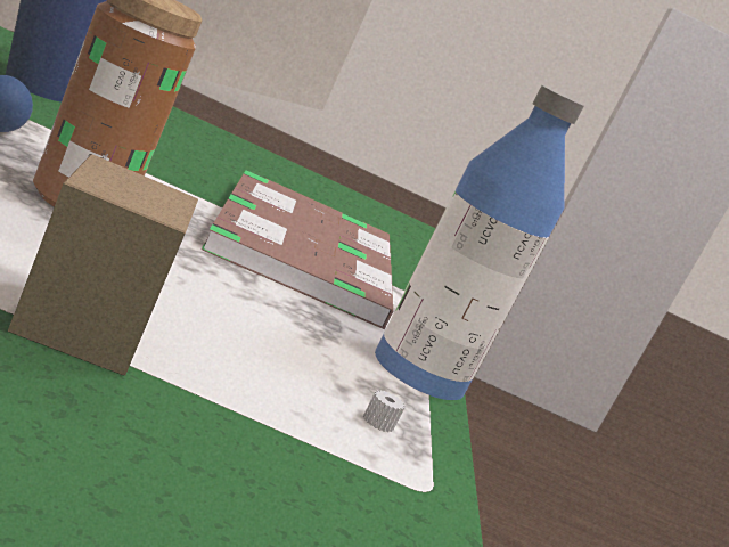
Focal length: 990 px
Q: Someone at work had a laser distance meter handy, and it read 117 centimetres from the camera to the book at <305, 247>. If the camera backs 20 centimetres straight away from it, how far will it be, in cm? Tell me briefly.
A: Going by the figure you gave, it's 137 centimetres.
